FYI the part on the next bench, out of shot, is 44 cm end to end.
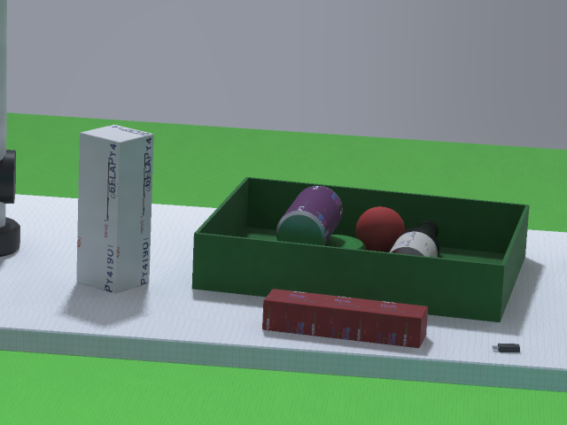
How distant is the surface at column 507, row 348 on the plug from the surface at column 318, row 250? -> 29 cm
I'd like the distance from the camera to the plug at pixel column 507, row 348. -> 271 cm
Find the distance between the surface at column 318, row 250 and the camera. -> 285 cm
